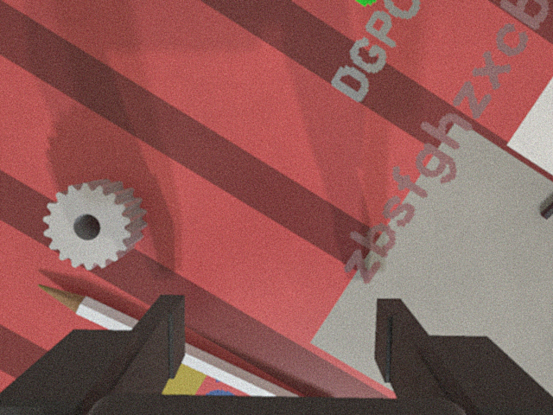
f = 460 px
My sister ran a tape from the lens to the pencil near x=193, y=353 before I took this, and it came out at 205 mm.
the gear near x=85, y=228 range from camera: 191 mm.
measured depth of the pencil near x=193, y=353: 205 mm.
